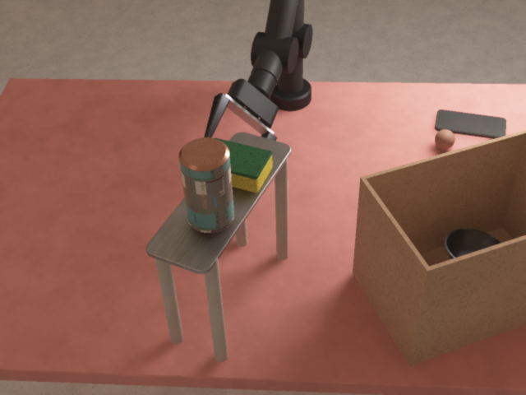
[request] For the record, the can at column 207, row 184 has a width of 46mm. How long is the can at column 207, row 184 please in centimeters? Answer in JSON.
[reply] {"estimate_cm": 9.7}
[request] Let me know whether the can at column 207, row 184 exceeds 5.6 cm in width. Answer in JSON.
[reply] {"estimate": false}
